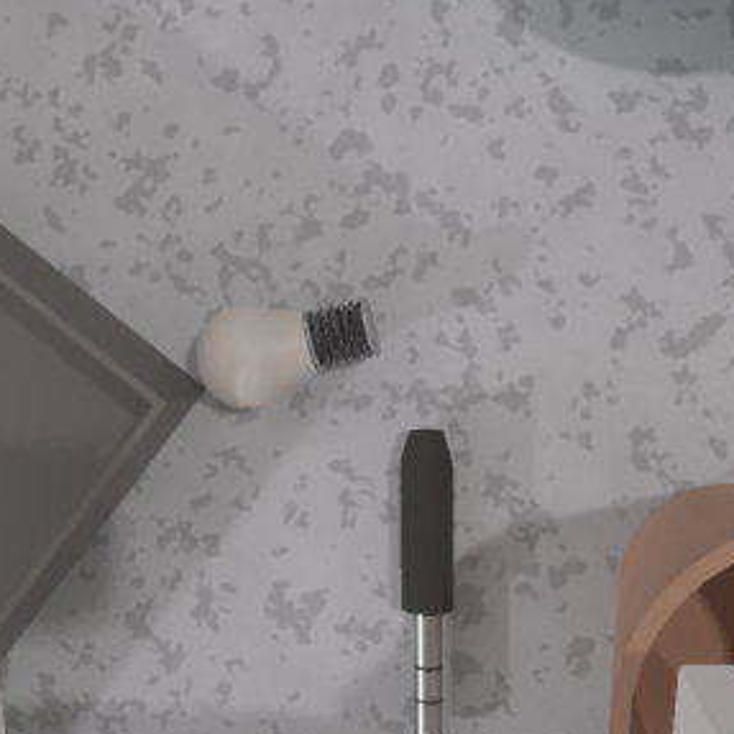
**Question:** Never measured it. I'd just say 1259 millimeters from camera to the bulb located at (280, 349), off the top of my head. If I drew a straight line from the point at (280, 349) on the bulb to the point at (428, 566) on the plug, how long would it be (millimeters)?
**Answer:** 58 millimeters.

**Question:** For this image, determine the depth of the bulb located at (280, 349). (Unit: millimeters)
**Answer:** 229 millimeters.

